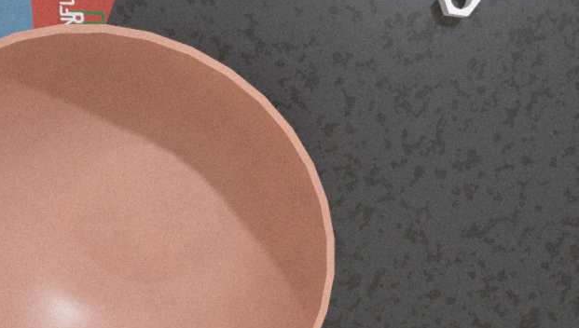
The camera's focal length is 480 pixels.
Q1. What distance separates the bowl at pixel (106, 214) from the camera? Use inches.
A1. 9.8 inches

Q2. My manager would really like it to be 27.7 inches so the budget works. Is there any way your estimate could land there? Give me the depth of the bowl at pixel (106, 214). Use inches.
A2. 9.8 inches

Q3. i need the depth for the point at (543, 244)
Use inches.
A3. 10.3 inches

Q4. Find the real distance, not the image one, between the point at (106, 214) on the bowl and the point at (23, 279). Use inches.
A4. 1.9 inches

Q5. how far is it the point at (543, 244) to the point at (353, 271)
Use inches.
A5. 4.2 inches

